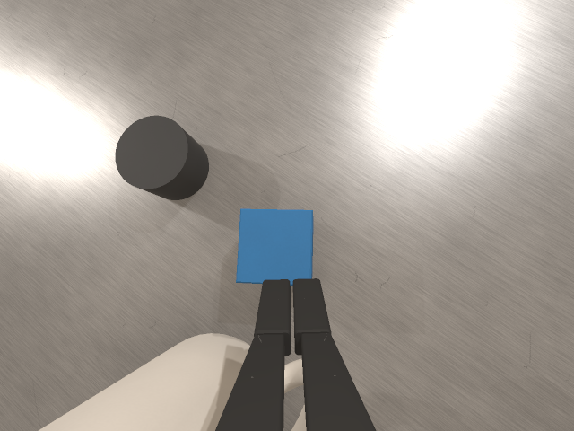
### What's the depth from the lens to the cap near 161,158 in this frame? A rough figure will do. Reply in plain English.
The depth of the cap near 161,158 is 15 cm.

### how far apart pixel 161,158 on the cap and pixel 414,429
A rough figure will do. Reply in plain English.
Measured in 3D, the distance from pixel 161,158 on the cap to pixel 414,429 is 19 cm.

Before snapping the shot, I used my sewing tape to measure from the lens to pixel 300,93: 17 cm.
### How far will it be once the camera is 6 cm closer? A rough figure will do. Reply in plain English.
That comes to 11 cm.

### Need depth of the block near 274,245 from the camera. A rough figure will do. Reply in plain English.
The camera is separated from the block near 274,245 by 12 cm.

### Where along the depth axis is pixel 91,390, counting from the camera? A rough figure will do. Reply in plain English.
The distance from the camera to pixel 91,390 is 16 cm.

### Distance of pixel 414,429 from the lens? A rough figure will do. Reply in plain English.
The camera depth at pixel 414,429 is 14 cm.

